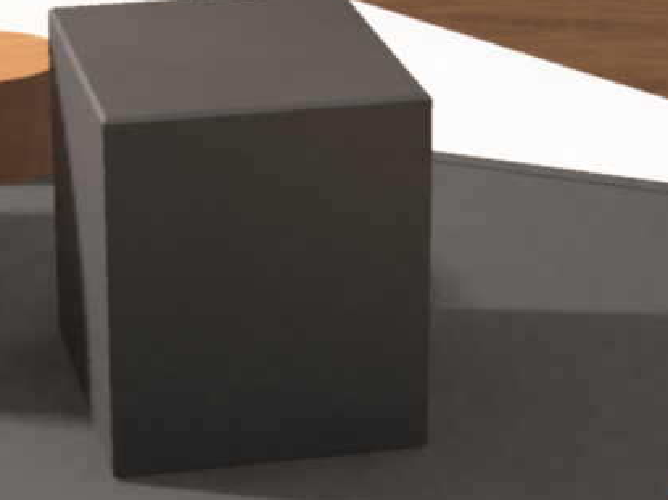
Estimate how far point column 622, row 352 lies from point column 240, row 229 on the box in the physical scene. 3.6 inches
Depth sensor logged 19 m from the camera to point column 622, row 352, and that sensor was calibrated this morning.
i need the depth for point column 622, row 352 It looks closer to 19.2 inches, so I'd double-check that 19 m.
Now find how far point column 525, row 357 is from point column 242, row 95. 3.5 inches
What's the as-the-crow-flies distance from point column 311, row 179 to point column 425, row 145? 0.8 inches
